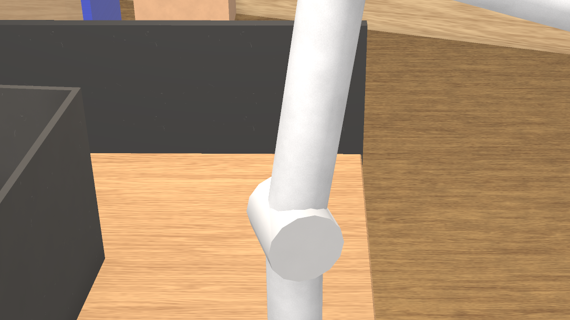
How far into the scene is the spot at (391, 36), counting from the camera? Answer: 397.3 cm
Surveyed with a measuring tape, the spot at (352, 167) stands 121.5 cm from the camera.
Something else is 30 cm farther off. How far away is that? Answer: 151.5 cm
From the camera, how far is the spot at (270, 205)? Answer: 77 cm
